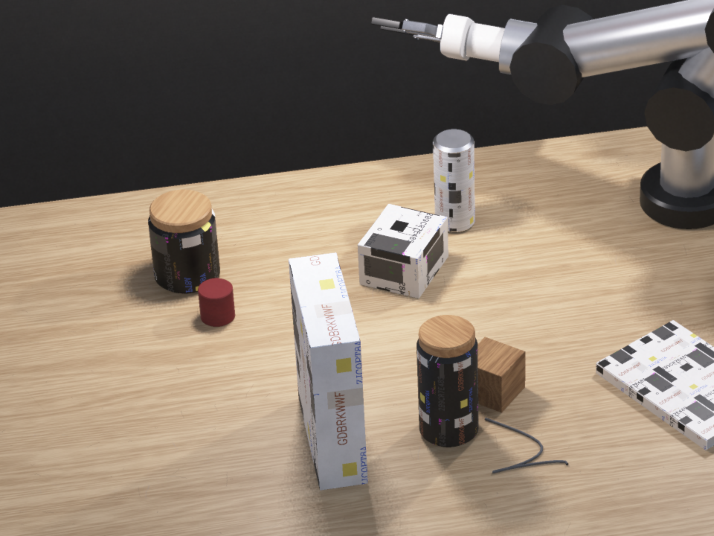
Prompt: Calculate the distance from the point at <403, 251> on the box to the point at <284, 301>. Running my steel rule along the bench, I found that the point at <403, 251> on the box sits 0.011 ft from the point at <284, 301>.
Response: 0.011 ft can't be right. It looks like about 0.5 ft.

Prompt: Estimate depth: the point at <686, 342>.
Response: About 9.3 ft

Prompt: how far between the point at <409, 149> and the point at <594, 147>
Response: About 1.4 ft

